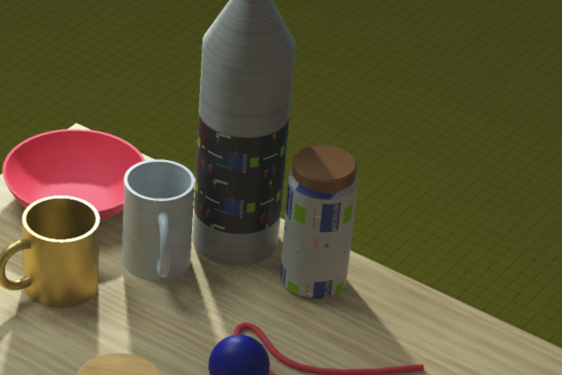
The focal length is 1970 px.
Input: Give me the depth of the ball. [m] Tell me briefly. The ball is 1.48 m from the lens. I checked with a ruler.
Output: Using the given value, 1.48 m.
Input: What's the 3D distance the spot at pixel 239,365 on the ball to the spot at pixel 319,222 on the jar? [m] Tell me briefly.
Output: 0.15 m
